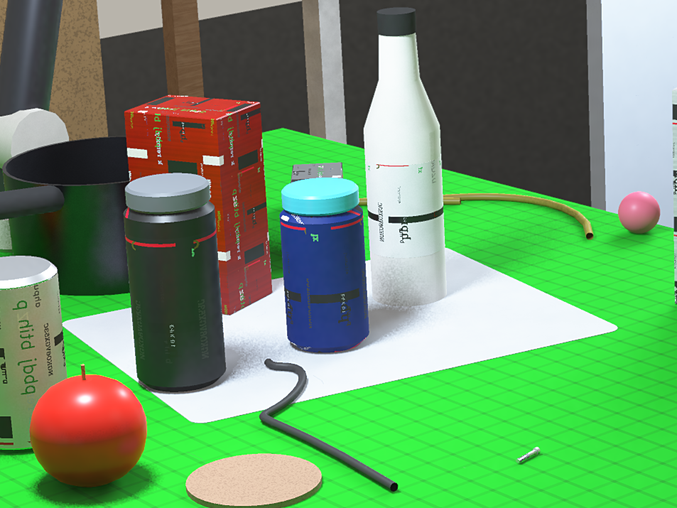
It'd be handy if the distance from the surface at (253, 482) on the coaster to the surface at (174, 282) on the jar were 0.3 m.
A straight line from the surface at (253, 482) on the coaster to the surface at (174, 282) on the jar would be 0.2 m long.
